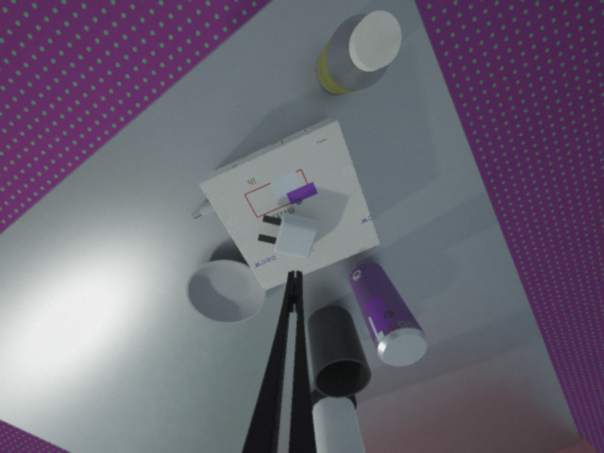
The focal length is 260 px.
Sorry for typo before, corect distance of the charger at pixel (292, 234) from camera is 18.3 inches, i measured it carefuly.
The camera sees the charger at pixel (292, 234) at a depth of 18.3 inches.
